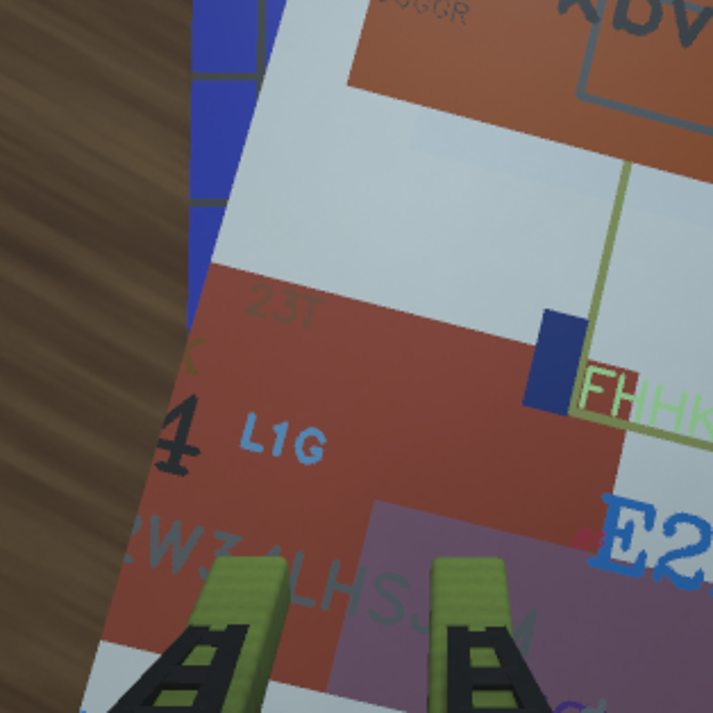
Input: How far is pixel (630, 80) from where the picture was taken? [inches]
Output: 6.5 inches
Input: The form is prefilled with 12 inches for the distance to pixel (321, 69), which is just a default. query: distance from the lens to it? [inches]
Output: 6.6 inches
